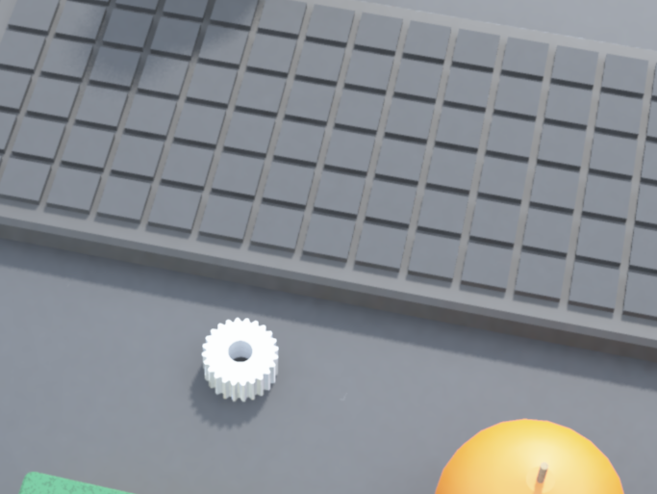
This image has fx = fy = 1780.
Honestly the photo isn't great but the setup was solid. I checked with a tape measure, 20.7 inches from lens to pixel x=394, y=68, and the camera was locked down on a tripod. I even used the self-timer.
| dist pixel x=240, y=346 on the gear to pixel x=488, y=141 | 3.7 inches. |
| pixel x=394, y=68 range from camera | 20.7 inches. |
